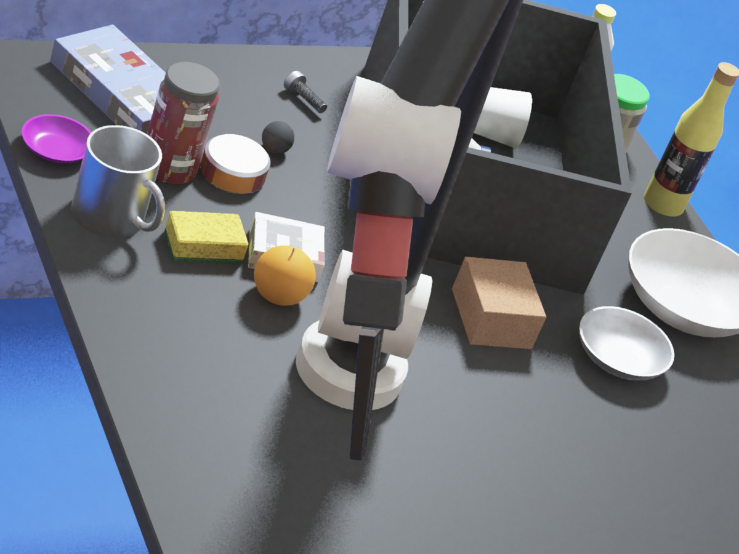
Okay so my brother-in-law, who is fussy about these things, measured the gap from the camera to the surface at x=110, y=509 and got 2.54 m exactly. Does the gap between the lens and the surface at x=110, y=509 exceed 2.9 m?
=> No
